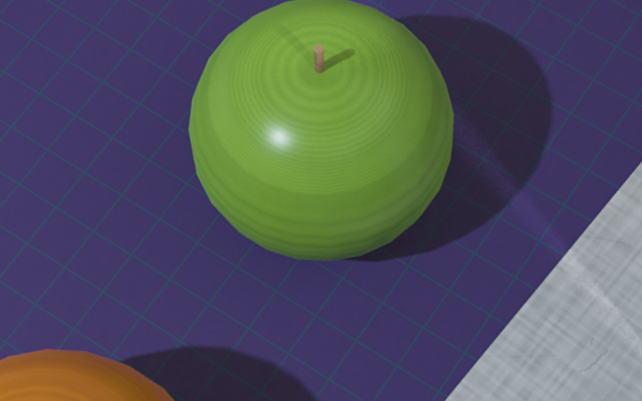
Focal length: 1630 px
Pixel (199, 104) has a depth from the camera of 435 mm.
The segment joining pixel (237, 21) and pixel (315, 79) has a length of 92 mm.
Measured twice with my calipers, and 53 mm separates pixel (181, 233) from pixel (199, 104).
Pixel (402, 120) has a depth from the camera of 424 mm.
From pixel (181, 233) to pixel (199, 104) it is 53 mm.
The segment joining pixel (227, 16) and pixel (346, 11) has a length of 80 mm.
